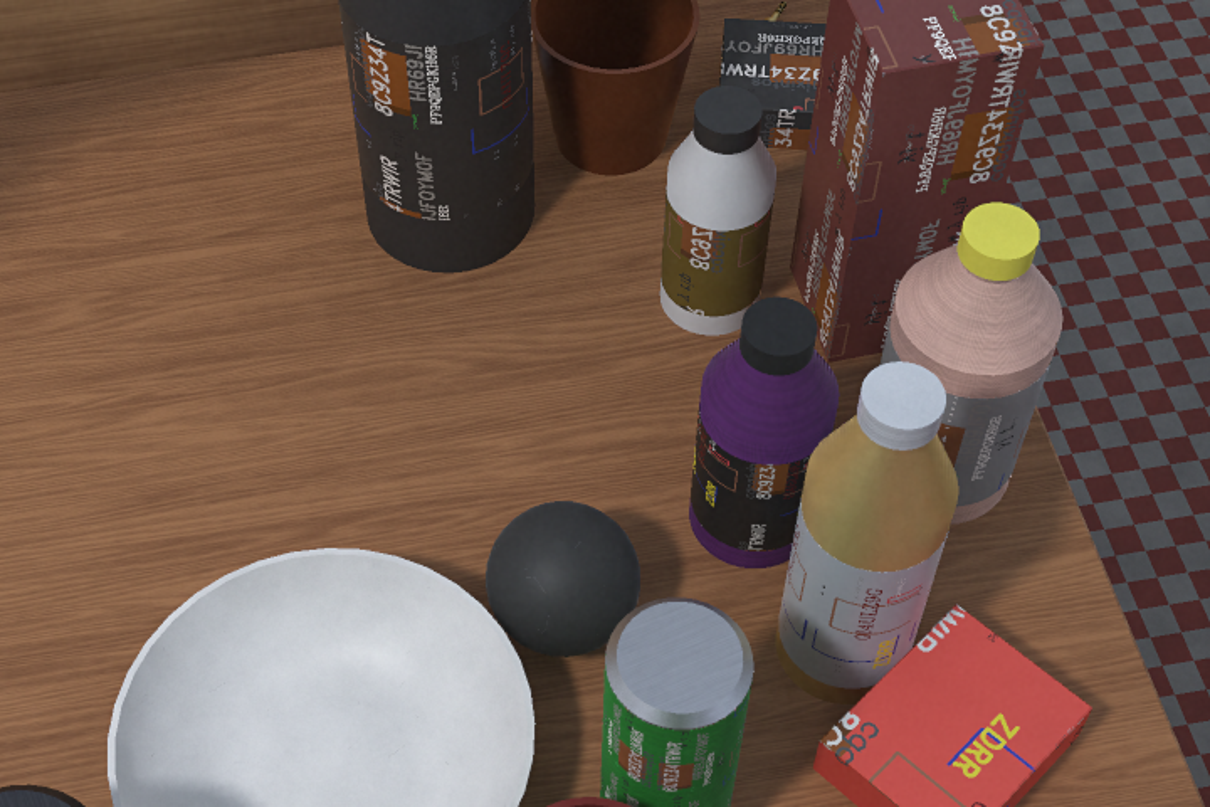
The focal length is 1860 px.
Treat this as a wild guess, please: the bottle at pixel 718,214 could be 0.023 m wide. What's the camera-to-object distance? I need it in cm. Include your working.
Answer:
Physical size ≈ 4.8 cm
Edges: (666, 206), (770, 214)
Apparent size = sqrt((770 - 666)^2 + (214 - 206)^2) = 104 px
Depth = focal length * physical size / apparent size = 1860 * 4.8 / 104 = 85.8 cm
